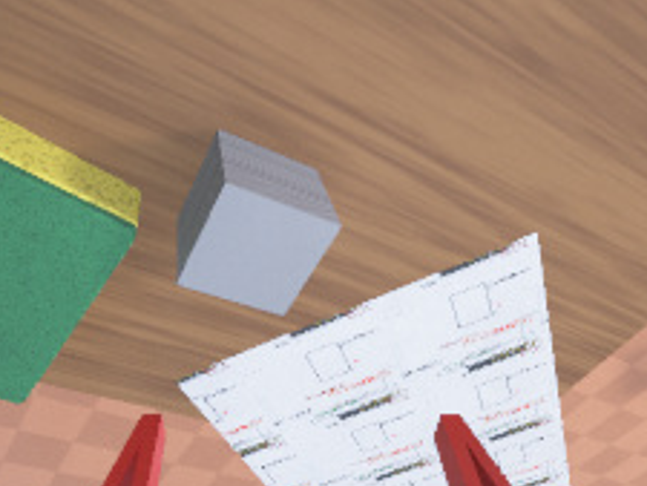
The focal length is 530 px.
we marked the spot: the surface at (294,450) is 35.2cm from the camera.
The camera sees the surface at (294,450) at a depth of 35.2cm.
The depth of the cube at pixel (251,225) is 19cm.
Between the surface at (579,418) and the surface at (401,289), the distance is 20.6cm.
